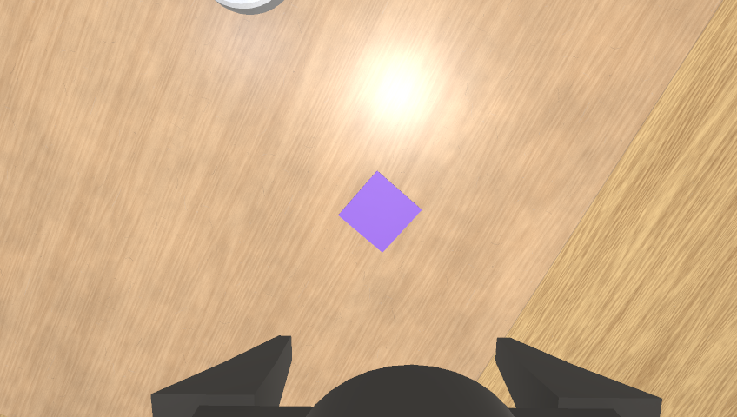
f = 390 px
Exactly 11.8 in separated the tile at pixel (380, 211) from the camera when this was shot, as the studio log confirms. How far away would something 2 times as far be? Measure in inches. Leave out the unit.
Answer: 23.6
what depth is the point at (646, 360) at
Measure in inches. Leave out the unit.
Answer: 34.8
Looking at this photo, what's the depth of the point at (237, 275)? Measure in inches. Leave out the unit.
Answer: 12.4
